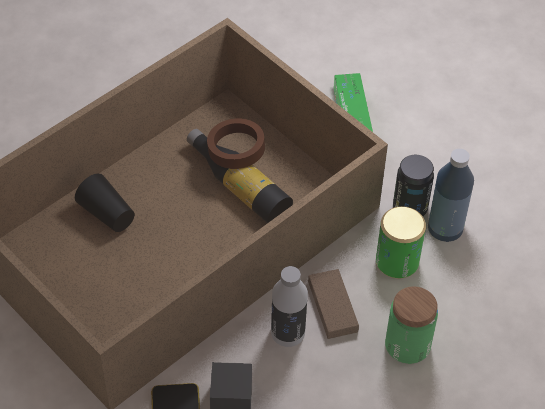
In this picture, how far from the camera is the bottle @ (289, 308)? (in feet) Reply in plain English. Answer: It's about 6.5 feet away.
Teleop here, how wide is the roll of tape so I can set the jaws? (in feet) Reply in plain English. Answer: 0.3 feet
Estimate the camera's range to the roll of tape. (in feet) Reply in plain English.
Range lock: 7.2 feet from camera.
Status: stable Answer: 7.2 feet, as you mentioned.
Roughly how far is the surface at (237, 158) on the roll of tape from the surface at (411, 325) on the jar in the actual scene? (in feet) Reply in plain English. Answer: It comes to 1.5 feet.
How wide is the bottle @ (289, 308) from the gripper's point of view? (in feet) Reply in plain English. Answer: 0.2 feet wide.
